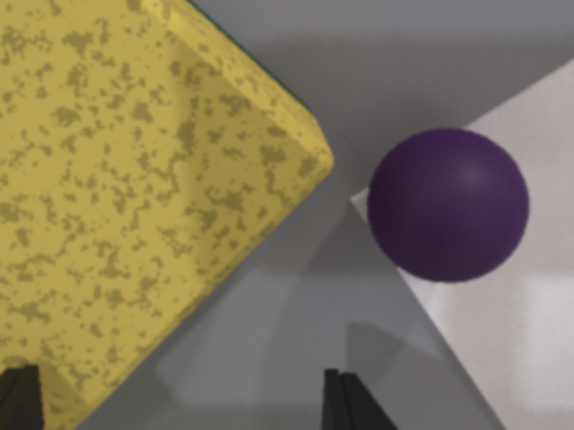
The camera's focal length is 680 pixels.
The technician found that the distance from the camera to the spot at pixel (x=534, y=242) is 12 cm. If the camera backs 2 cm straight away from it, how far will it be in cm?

14 cm.

